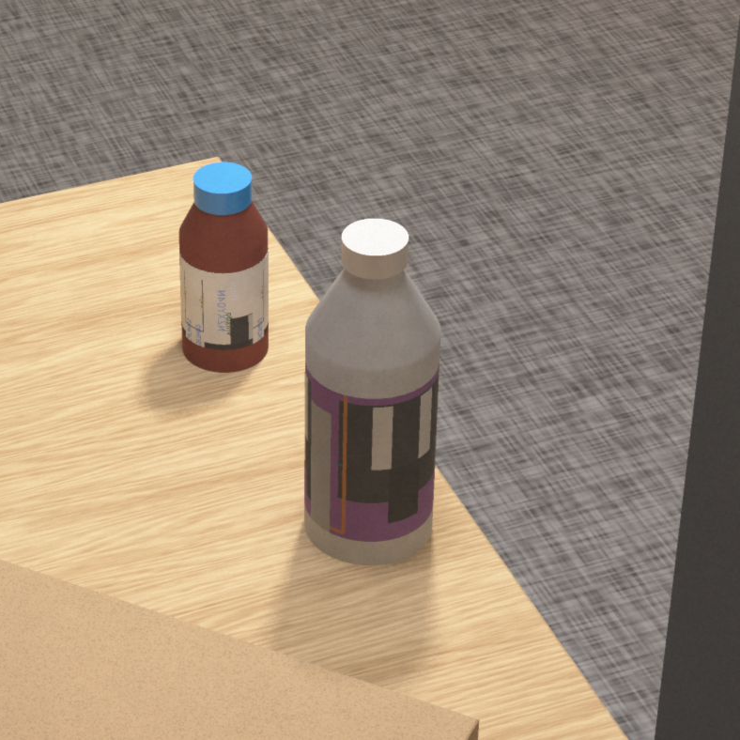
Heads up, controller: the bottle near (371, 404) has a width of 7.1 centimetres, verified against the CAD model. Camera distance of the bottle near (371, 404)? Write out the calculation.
Real span = 7.1 cm (from the question)
Endpoints: (305, 391), (438, 392)
Span in the image = sqrt((438 - 305)**2 + (392 - 391)**2) = 133 px
Focal length ~ 2600 px
Depth = focal length * real span / span in the image = 2600 * 7.1 / 133 = 138.8 cm
